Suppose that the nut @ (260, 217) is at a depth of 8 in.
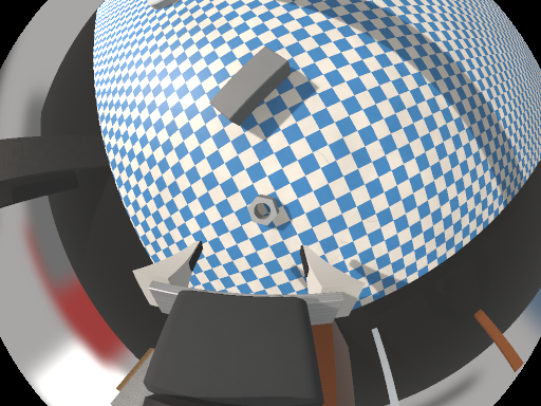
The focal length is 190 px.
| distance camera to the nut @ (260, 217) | 8 in. |
